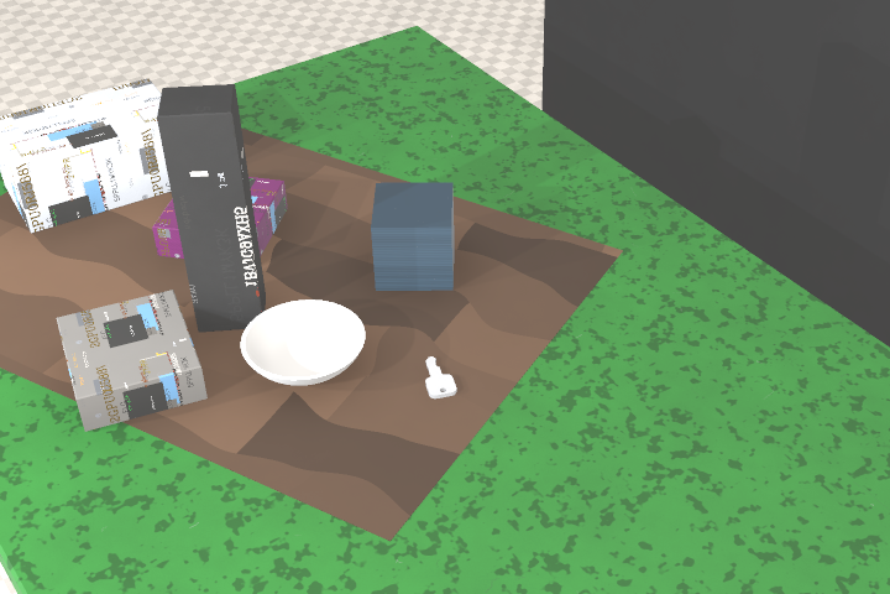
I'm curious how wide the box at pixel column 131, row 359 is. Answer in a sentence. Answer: It's about 7.6 cm across.
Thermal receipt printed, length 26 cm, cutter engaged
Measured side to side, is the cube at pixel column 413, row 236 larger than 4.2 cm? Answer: Yes
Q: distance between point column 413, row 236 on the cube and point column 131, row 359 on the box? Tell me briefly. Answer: ~20.3 cm
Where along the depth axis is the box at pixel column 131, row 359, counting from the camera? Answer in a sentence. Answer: It's about 79.5 cm away.
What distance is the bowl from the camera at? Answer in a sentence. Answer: I'd say 84.7 cm.
